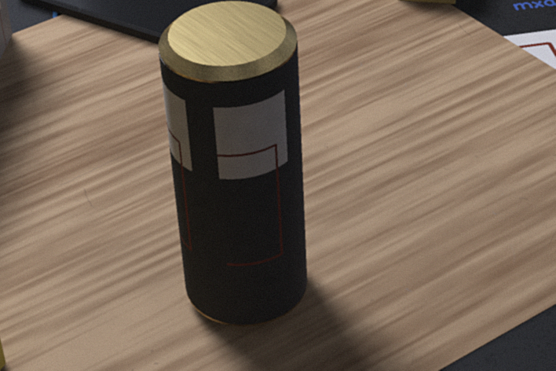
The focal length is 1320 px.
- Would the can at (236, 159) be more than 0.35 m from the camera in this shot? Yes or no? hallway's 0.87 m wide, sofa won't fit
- yes
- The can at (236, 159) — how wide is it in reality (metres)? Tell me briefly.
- Around 0.05 m across.
